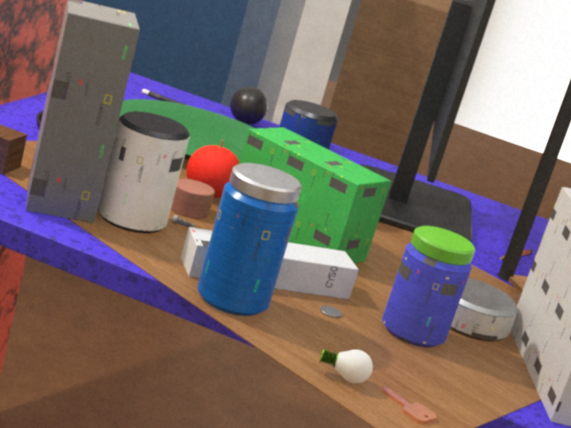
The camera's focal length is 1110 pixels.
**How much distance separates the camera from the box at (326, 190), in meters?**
1.197 meters

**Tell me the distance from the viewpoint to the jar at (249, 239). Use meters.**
0.991 meters

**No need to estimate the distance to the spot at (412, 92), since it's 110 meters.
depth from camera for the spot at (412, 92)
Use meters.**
I think there's been a mix-up: it looks like 3.816 meters, not 110 meters.

